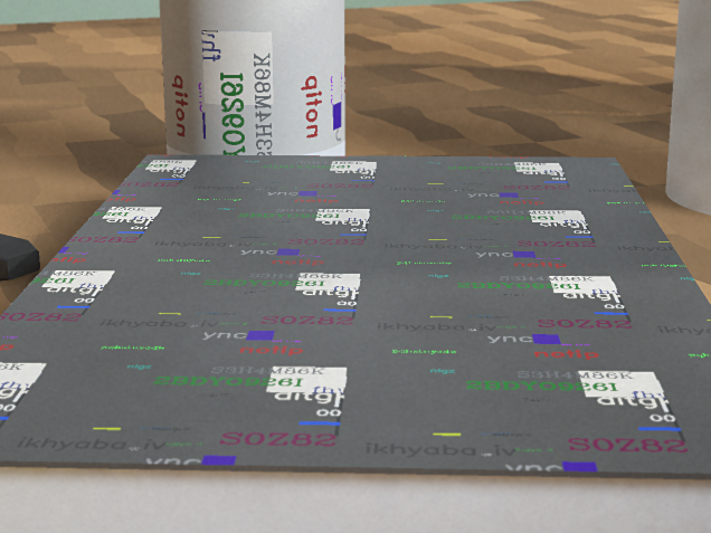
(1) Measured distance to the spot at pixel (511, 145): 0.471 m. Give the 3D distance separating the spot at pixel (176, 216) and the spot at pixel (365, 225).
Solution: 0.047 m
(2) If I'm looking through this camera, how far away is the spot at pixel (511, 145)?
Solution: 0.471 m
